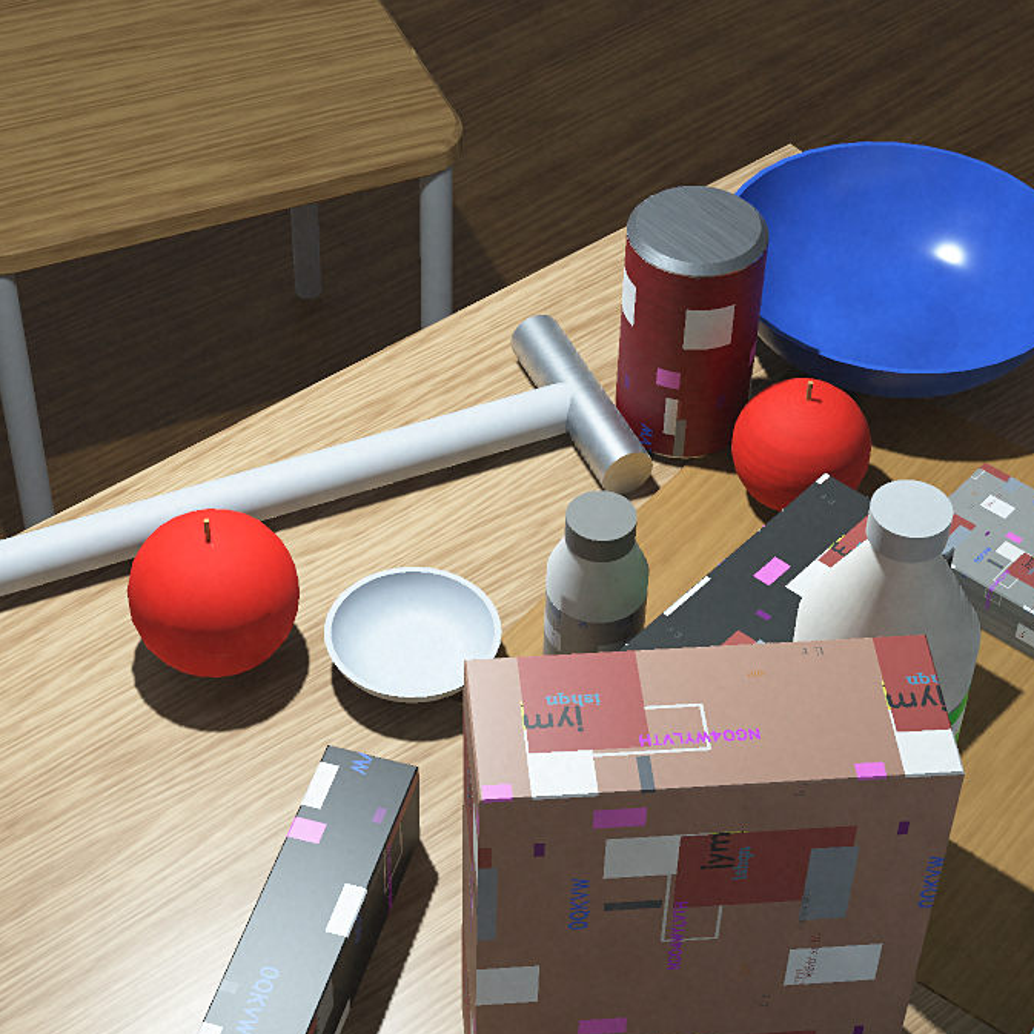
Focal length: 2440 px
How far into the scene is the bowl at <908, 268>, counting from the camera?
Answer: Approximately 1292 mm
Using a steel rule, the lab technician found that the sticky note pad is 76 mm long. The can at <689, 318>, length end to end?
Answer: Approximately 132 mm
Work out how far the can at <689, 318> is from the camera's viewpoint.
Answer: Approximately 1128 mm
